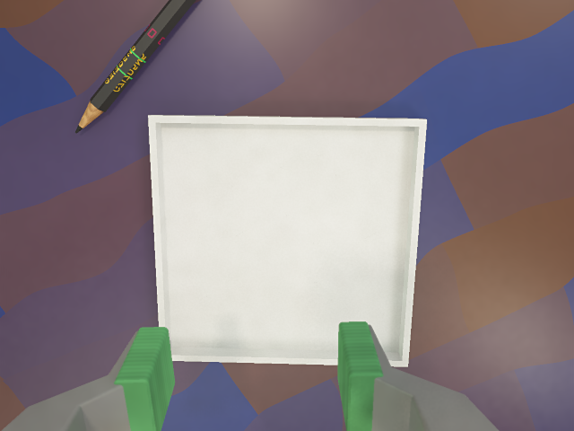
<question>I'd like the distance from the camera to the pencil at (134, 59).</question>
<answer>217 millimetres.</answer>
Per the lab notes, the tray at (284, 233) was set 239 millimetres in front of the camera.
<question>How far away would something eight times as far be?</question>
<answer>1912 millimetres.</answer>
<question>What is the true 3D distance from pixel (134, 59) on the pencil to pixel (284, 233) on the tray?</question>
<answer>106 millimetres.</answer>
